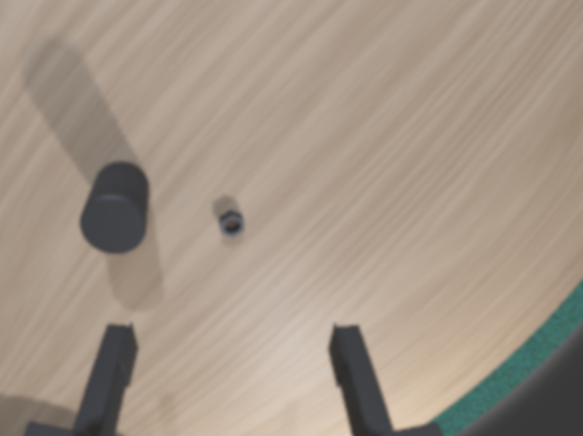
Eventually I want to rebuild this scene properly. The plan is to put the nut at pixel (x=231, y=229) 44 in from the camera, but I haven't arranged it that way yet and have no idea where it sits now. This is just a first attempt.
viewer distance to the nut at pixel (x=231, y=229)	8 in
